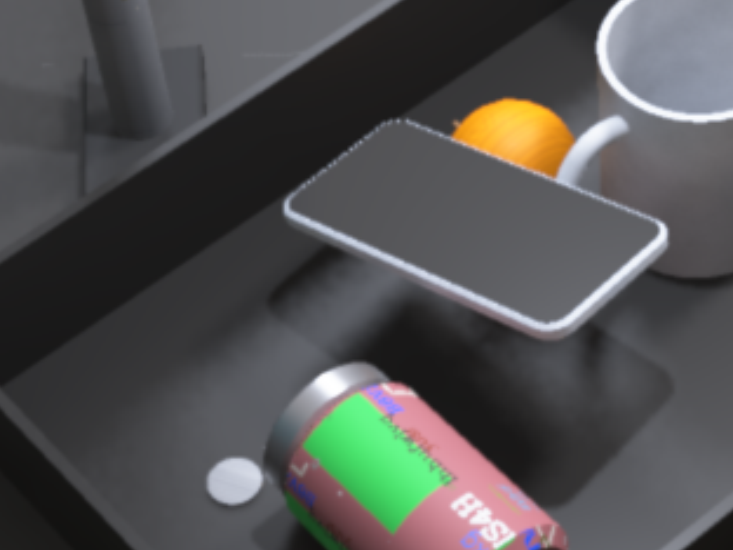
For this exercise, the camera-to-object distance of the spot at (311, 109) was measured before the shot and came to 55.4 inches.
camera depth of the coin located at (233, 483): 51.6 inches
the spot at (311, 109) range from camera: 55.4 inches
